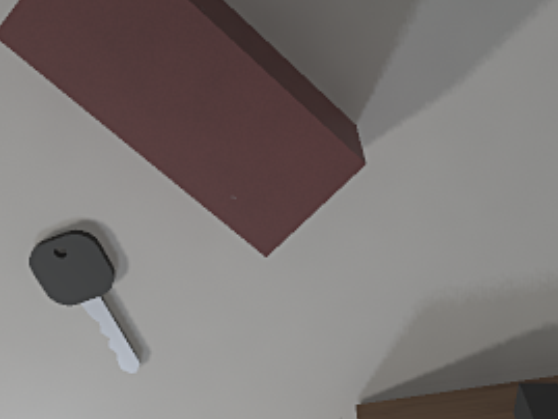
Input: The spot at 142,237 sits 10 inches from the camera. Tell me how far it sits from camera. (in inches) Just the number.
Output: 10
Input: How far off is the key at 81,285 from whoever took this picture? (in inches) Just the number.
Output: 10.2
